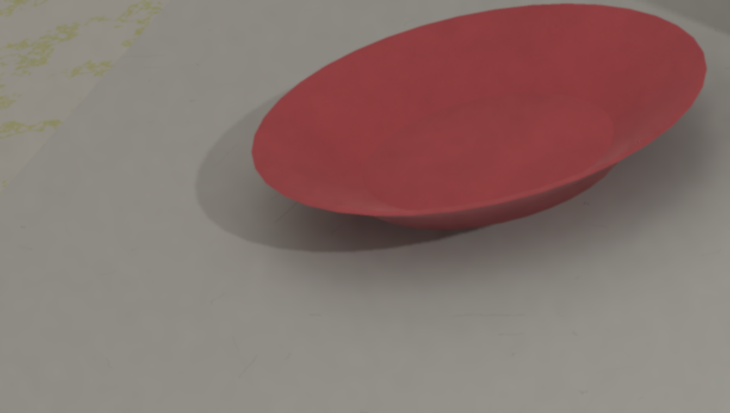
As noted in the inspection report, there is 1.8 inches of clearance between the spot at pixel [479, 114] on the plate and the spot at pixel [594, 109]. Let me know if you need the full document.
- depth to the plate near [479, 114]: 39.4 inches
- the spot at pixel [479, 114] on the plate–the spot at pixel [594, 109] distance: 1.8 inches
